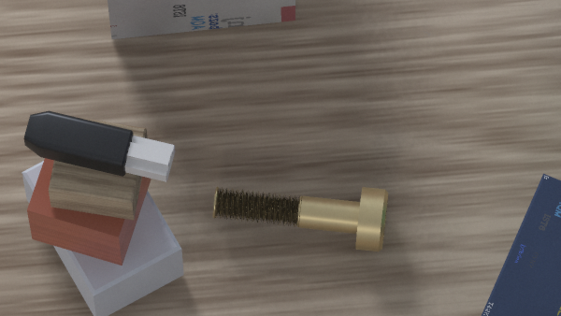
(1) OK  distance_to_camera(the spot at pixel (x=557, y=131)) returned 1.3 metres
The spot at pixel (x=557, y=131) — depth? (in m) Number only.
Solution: 1.3
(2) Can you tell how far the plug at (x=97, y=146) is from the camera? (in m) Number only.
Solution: 1.22
